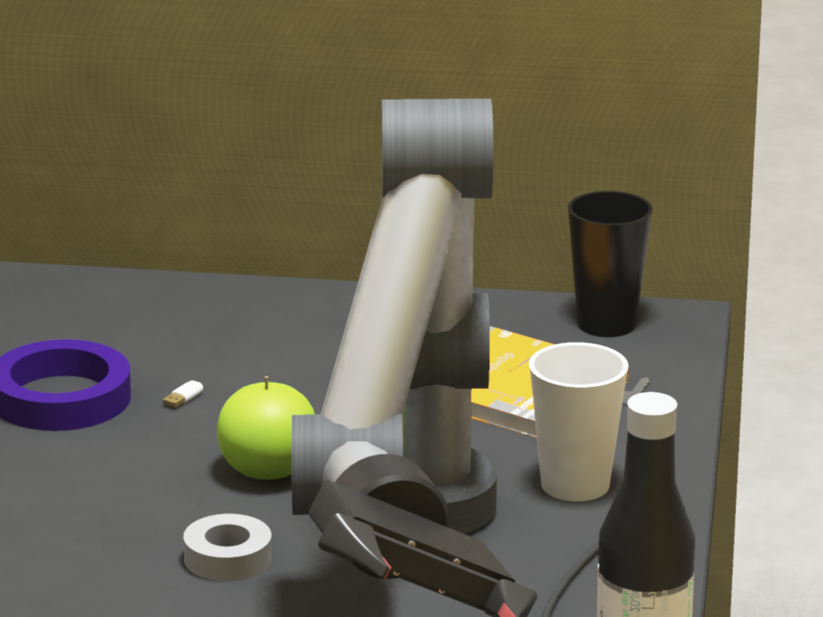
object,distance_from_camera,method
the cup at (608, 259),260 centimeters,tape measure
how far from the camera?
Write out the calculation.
Distance ~ 260.0 cm, as given
There's nothing to calculate: the depth is 260.0 cm.
